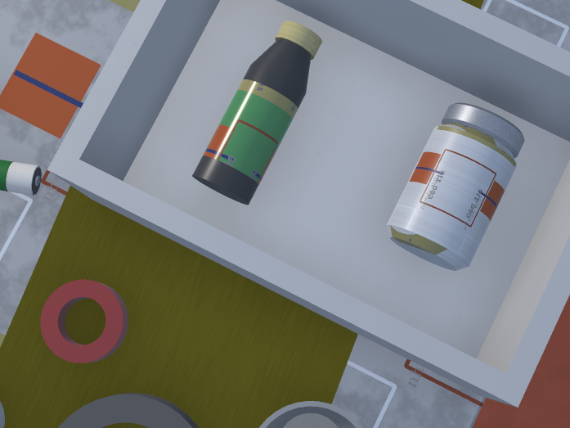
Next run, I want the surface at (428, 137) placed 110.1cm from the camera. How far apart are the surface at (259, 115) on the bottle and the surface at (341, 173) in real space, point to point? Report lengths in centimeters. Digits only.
7.7
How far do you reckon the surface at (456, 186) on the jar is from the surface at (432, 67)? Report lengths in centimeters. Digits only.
10.1
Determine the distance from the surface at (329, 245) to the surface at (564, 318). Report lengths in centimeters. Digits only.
98.2
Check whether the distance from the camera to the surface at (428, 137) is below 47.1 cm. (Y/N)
N
